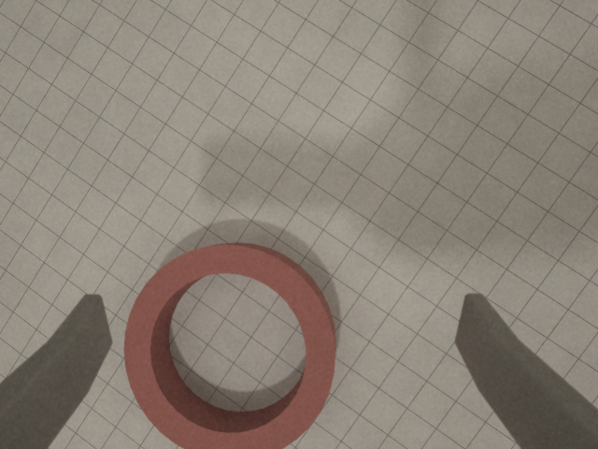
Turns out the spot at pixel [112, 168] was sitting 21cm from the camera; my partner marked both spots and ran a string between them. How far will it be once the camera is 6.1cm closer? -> 14.9cm
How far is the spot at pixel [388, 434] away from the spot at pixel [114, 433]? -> around 12.8cm
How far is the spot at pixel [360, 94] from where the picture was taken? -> around 19.9cm
